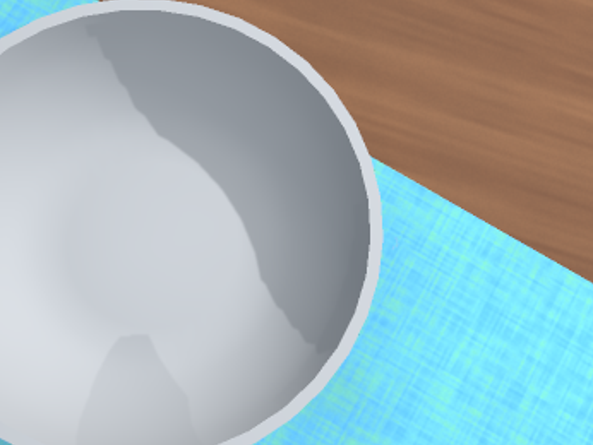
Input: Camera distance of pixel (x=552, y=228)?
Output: 24.8 centimetres
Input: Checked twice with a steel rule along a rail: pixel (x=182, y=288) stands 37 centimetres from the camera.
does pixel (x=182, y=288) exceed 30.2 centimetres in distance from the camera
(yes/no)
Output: yes
